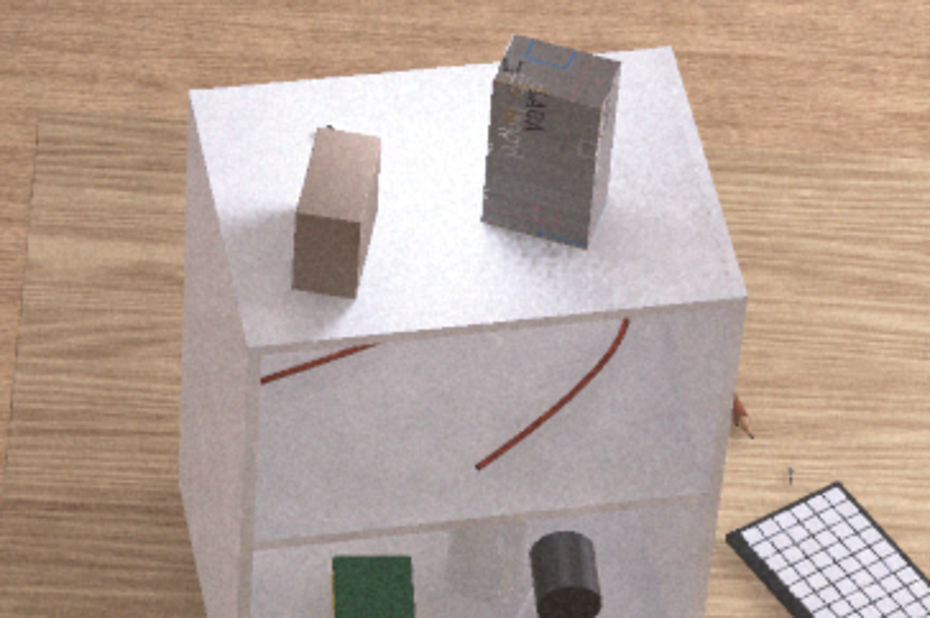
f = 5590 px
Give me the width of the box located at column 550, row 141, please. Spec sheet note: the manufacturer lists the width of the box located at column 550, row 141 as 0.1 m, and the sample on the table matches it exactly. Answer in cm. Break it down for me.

Actual size ≈ 10.0 cm (from the question)
So the width is 10.0 cm.
